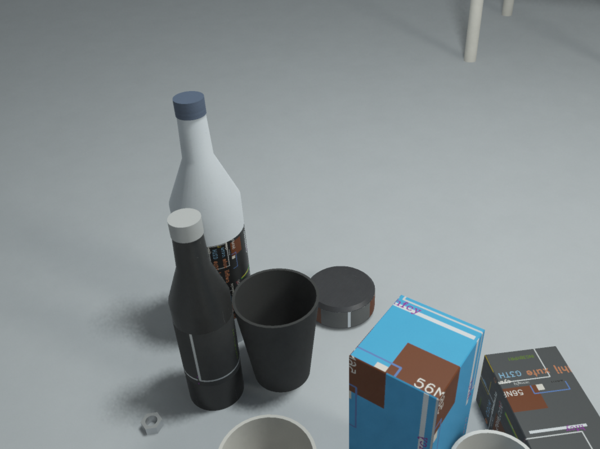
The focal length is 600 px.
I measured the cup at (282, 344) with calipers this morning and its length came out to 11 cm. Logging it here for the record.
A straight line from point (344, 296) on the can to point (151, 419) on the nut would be 22 cm long.
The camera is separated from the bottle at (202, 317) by 48 cm.
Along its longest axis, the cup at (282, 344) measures 11 cm.
